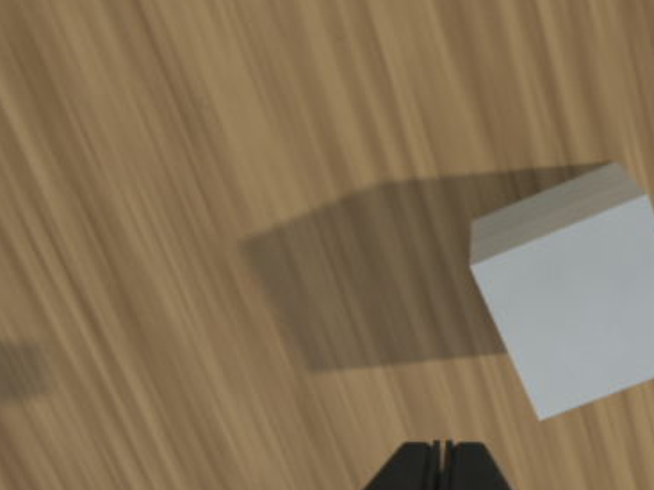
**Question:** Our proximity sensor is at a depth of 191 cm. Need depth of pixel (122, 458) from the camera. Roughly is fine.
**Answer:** 22 cm

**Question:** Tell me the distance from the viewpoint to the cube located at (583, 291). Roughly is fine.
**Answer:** 15 cm

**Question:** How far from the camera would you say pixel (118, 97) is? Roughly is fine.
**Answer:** 19 cm

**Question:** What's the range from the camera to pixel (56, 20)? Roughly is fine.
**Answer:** 19 cm

